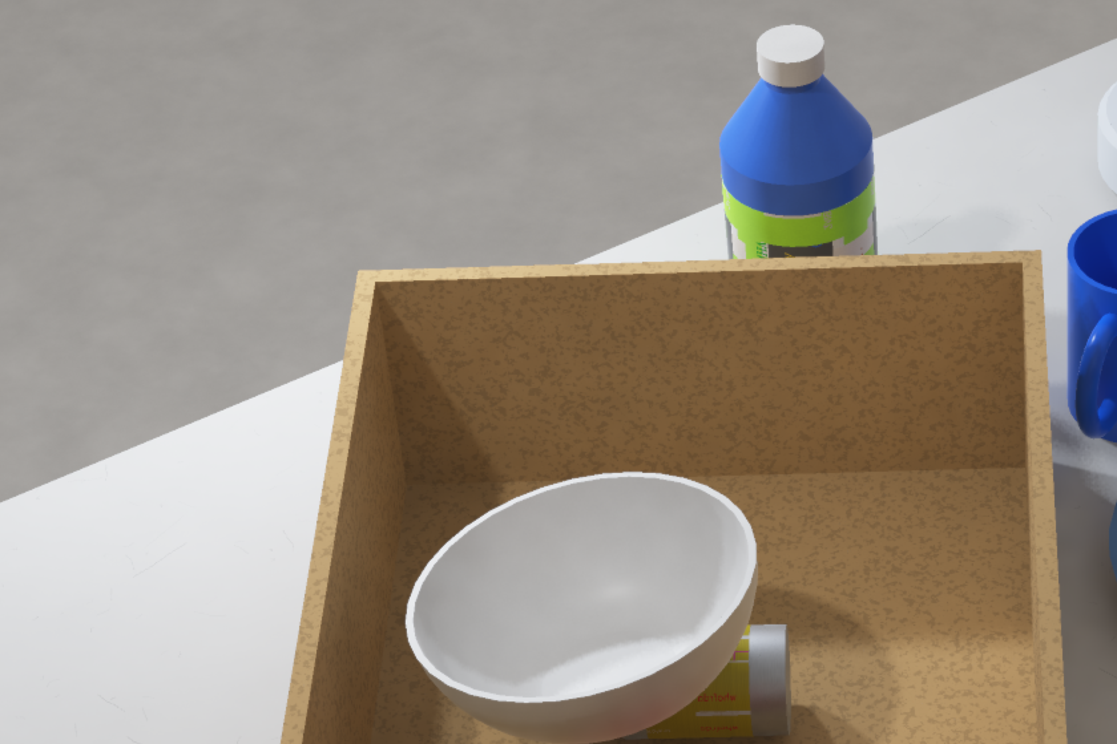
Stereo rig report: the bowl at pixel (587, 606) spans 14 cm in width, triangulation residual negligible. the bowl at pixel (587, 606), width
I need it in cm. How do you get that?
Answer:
True size = 14.0 cm, as given
Answer: 14.0 cm
